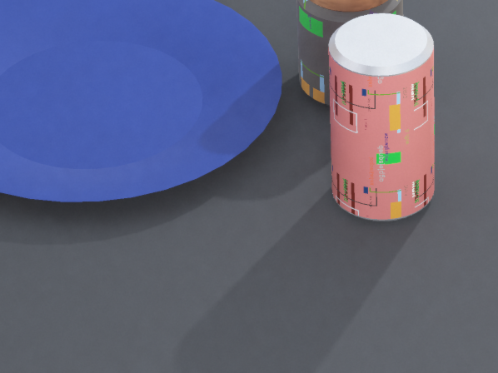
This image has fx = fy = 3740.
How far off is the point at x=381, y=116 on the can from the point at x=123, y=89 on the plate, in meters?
roughly 0.24 m

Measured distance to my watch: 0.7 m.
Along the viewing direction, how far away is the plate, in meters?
roughly 2.5 m

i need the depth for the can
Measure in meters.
roughly 2.34 m

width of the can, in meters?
roughly 0.06 m

